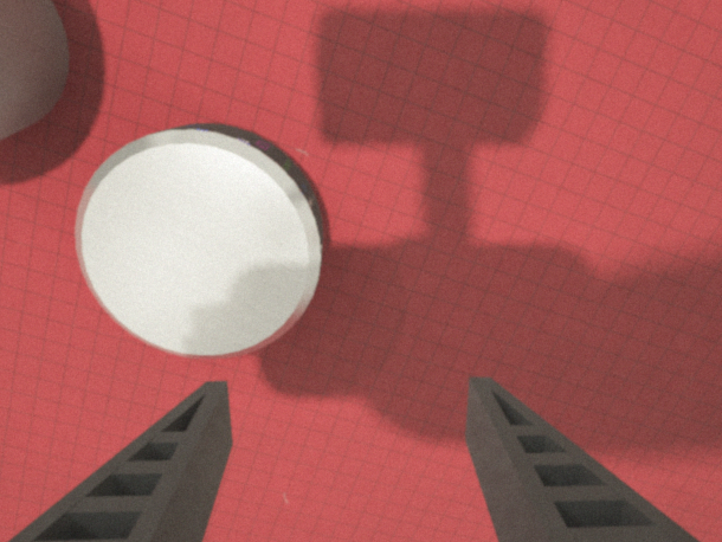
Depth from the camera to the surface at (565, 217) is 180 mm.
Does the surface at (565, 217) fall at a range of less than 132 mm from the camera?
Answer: no
